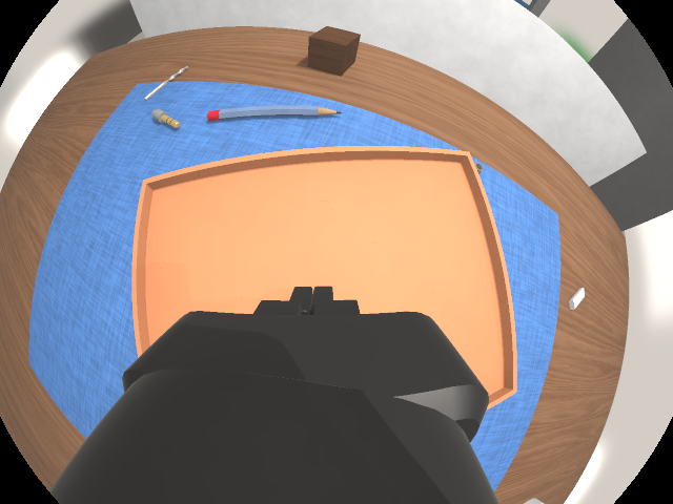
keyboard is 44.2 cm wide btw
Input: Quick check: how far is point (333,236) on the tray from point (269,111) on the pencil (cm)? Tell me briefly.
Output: Estimated: 11.8 cm.
